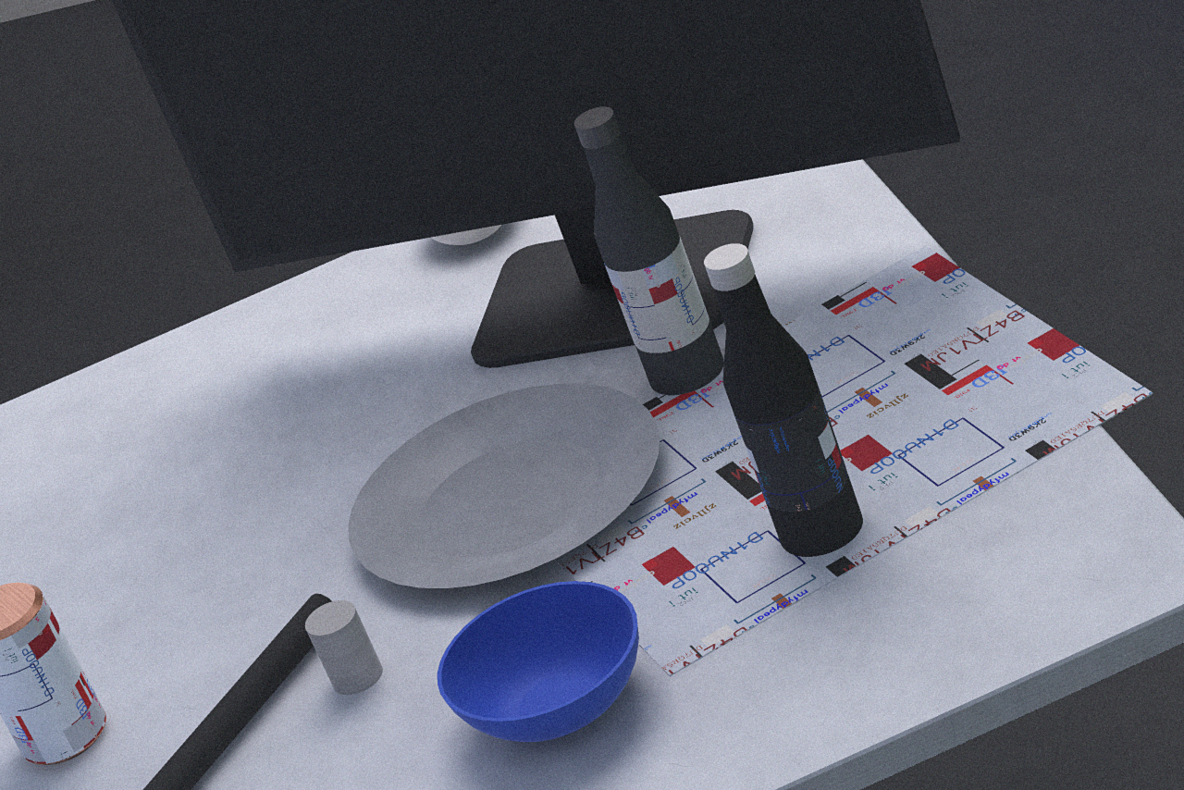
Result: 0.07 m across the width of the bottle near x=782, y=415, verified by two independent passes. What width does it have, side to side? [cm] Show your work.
True span ≈ 7.0 cm, as given
There's nothing to calculate: the width is 7.0 cm.
